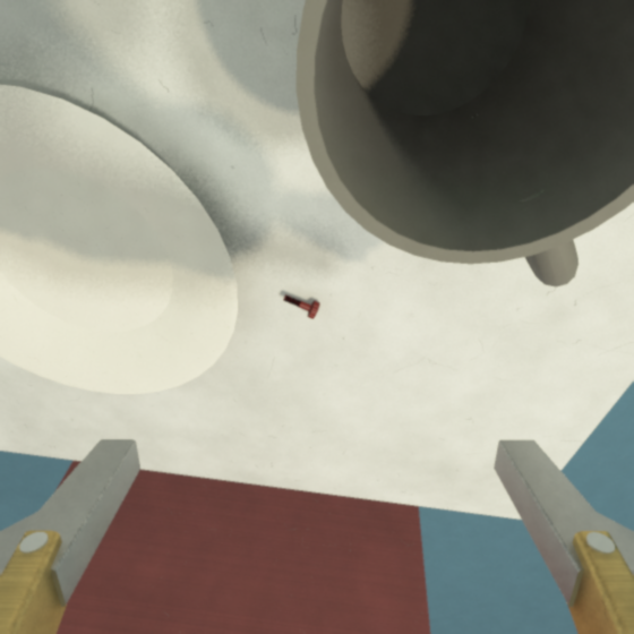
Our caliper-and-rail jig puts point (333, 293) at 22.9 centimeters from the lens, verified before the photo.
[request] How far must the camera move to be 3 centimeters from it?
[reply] 19.9 centimeters
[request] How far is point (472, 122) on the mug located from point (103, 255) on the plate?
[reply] ~17.8 centimeters
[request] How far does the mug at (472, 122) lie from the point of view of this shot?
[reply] ~14.7 centimeters
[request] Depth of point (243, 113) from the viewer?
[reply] ~17.7 centimeters
